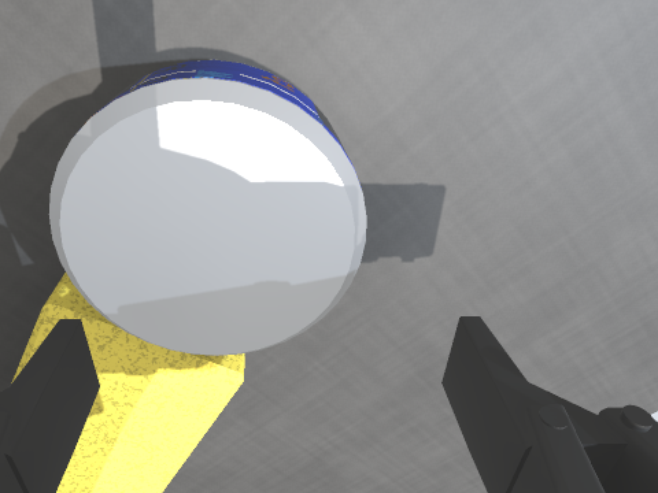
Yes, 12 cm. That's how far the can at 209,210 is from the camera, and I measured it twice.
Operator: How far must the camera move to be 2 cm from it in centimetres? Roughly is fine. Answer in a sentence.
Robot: That comes to 10 cm.
